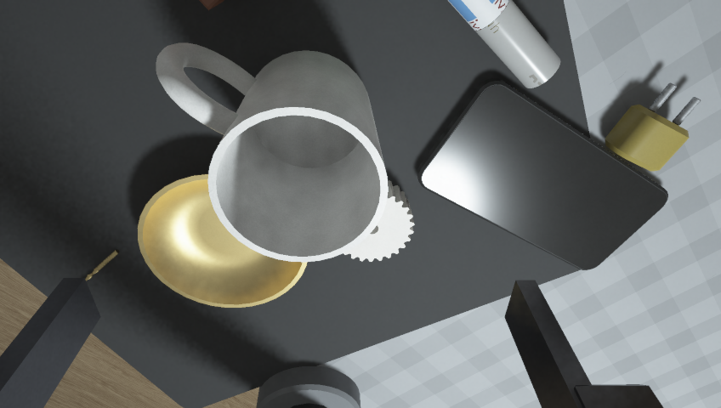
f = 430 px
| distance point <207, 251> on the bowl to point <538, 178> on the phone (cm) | 21.7 |
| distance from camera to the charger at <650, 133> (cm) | 23.6 |
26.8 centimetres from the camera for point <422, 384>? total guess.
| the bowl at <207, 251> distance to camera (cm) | 28.5 |
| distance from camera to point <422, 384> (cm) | 38.1 |
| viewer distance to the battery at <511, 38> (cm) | 20.8 |
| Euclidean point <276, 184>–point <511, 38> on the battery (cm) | 13.8 |
